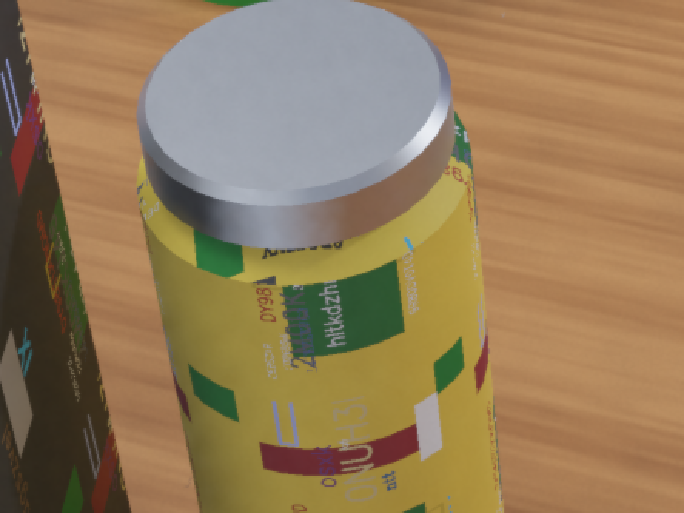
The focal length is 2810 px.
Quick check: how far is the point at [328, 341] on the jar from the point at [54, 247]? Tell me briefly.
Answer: ~6.3 cm
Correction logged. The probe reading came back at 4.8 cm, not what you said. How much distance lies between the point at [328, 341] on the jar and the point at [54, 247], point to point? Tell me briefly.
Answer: 4.8 cm, as you mentioned.
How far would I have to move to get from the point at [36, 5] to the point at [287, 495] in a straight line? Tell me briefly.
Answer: 21.3 cm
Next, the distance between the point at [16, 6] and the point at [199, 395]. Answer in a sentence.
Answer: It comes to 6.8 cm.
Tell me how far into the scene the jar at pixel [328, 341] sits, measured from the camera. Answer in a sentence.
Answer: That's 40.9 cm.
